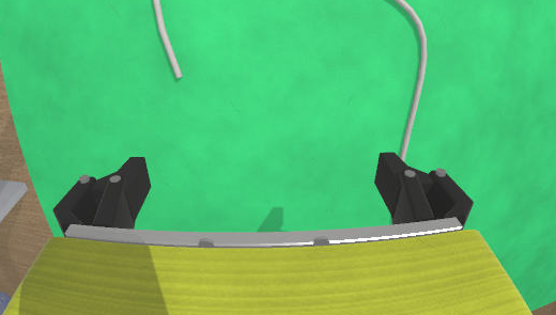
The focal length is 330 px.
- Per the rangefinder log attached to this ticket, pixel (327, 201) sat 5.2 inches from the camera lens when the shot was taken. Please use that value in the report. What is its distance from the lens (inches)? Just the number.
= 5.2
